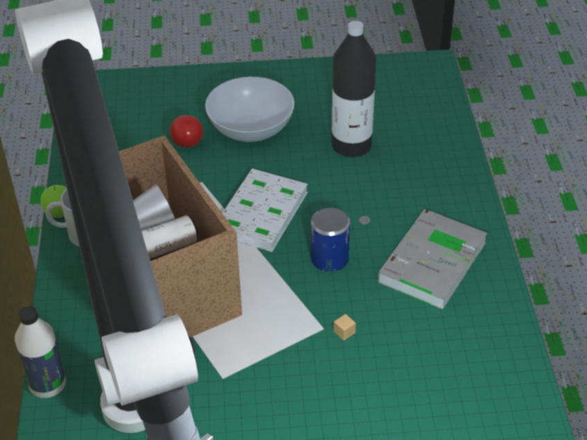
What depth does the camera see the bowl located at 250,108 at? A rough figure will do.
2.5 m
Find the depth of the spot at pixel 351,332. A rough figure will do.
2 m
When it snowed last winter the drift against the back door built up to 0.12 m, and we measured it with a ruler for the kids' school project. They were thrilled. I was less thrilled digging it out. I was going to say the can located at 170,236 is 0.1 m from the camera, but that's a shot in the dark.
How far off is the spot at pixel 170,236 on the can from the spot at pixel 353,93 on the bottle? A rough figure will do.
0.5 m
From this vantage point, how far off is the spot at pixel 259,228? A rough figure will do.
2.2 m
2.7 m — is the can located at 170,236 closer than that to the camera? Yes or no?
yes
